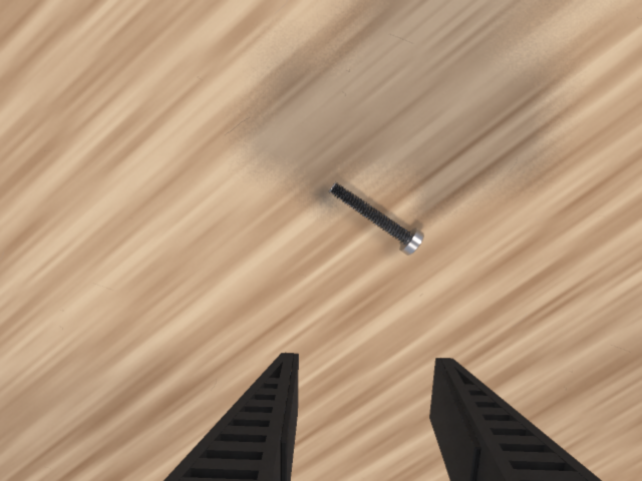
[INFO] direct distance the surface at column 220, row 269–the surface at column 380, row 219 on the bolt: 0.072 metres
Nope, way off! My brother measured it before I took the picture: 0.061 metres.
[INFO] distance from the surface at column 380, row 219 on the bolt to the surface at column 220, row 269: 0.061 metres
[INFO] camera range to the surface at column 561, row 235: 0.157 metres
